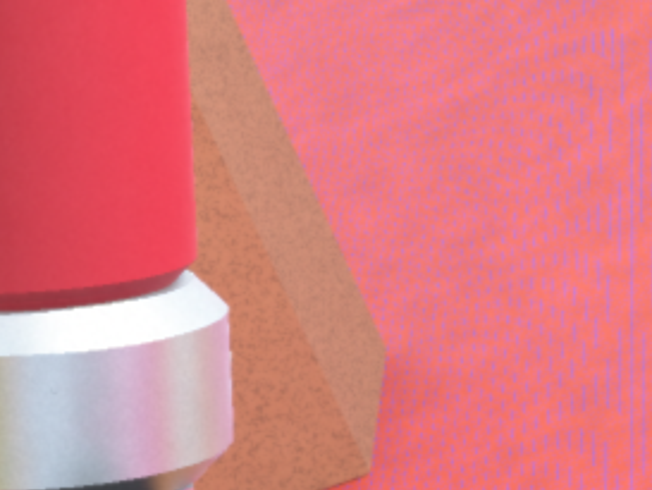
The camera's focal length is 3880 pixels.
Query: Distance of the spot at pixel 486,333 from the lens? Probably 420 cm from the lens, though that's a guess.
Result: 335 cm.
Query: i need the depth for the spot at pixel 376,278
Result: Looks like 356.7 cm.
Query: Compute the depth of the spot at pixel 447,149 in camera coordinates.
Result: The depth is 379.1 cm.
